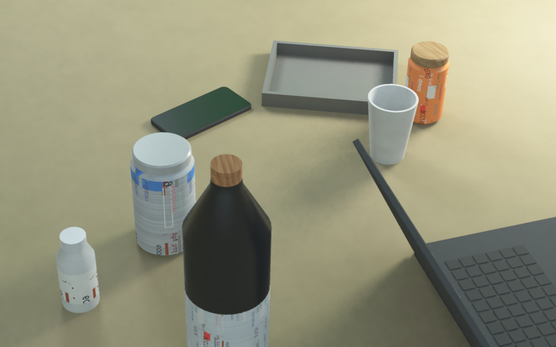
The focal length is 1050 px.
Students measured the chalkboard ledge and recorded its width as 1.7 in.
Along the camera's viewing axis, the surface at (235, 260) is 39.4 in out.
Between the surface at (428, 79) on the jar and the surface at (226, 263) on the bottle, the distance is 24.7 in.
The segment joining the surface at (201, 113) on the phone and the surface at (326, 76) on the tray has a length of 8.8 in.
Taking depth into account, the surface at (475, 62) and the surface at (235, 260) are 33.5 in apart.
